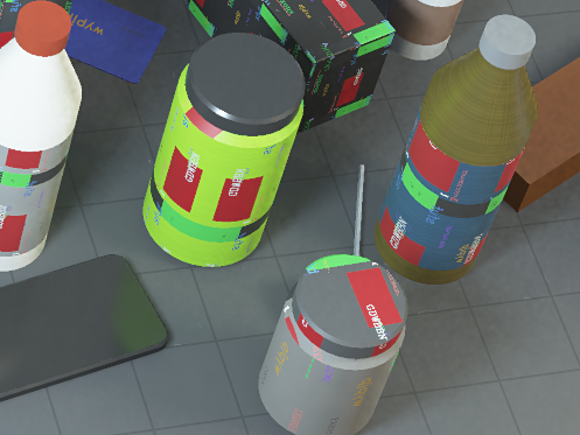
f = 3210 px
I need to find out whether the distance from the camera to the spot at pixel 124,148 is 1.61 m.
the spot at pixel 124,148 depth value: 1.99 m
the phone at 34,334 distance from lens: 1.88 m
